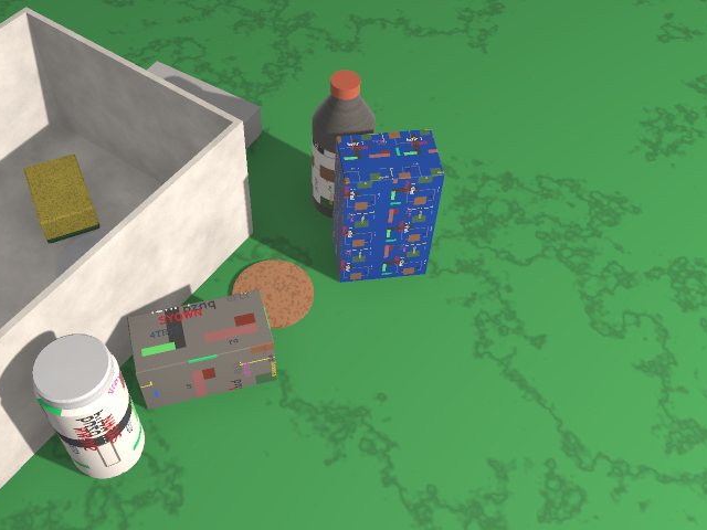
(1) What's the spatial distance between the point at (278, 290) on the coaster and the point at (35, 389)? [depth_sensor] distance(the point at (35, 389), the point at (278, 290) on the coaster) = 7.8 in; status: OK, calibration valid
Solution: 7.8 in
